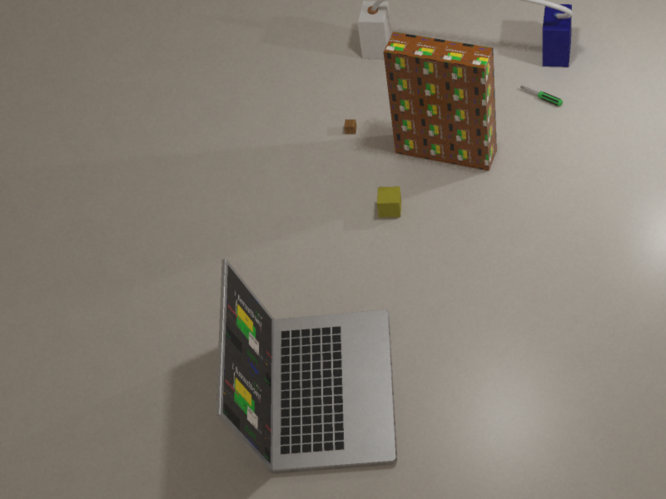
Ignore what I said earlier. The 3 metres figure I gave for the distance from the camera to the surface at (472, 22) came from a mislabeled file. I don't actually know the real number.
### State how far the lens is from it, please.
3.07 metres

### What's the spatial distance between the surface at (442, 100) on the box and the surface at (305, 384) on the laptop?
0.62 metres

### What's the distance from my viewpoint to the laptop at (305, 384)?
2.51 metres

